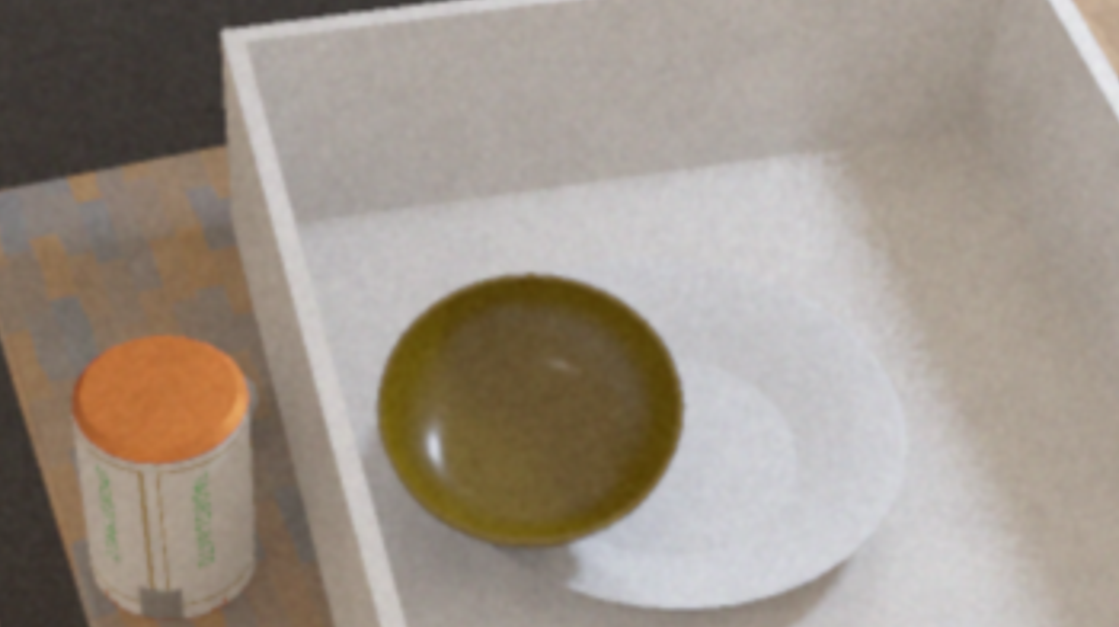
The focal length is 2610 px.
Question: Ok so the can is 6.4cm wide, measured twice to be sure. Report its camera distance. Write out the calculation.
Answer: Real span ≈ 6.4 cm (from the question)
Edge pixels: (82, 483), (251, 473)
Span in pixels = sqrt((251 - 82)^2 + (483 - 473)^2) = 169 px
Depth = focal length * real span / span in pixels = 2610 * 6.4 / 169 = 98.8 cm
